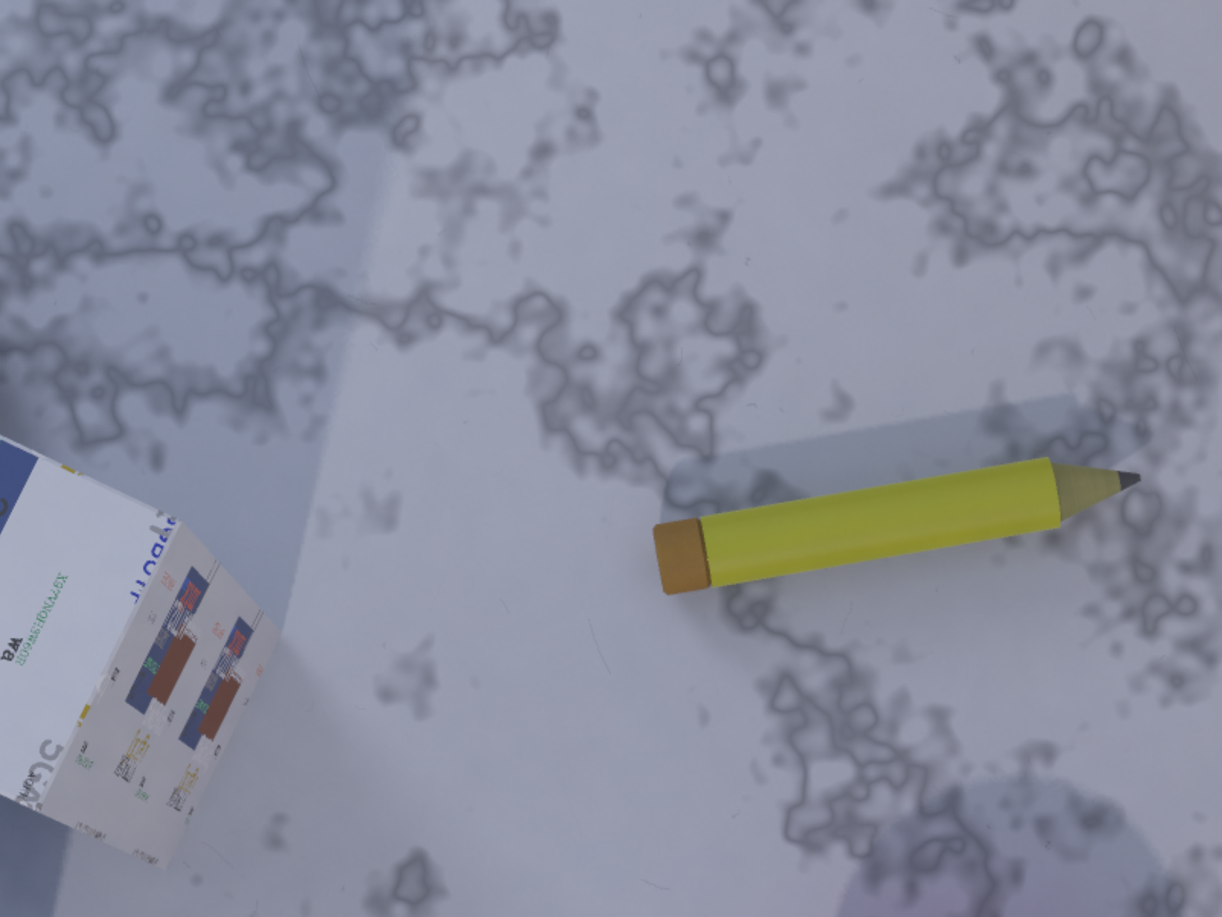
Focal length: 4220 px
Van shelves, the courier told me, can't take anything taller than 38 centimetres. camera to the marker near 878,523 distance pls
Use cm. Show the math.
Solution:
Actual size ≈ 11.8 cm
Endpoints: (659, 560), (1141, 477)
Apparent size = √((1141 − 659)² + (560 − 477)²) = 489 px
Depth = focal length × actual size / apparent size = 4220 × 11.8 / 489 = 101.8 cm
